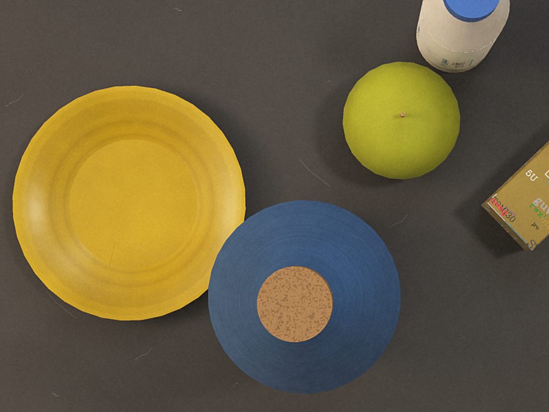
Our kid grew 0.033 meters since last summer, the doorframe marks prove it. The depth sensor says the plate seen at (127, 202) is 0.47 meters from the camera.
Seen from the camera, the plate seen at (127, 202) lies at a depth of 0.47 meters.
